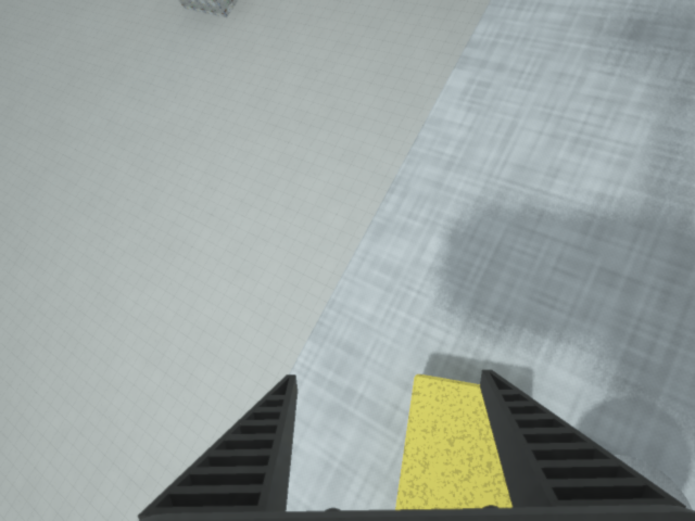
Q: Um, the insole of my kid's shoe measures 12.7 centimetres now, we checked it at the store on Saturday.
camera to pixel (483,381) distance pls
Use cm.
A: 15.7 centimetres
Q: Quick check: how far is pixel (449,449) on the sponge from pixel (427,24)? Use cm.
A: 140.5 centimetres
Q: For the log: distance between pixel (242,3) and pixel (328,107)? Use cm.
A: 65.5 centimetres
